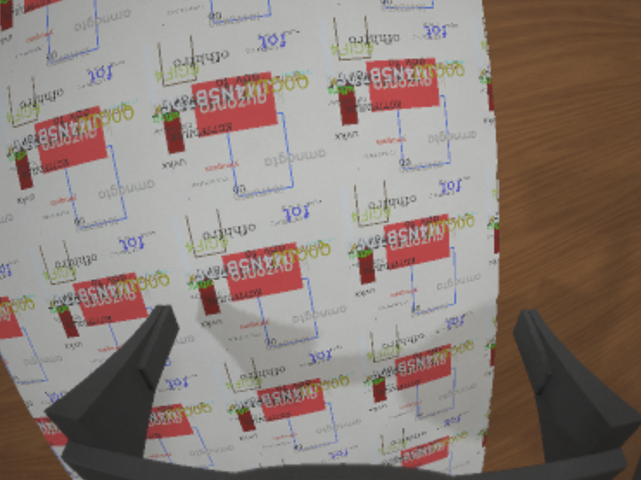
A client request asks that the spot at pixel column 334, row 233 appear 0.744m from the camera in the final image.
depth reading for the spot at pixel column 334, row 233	0.139m
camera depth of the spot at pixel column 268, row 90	0.122m
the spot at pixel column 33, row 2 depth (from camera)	0.097m
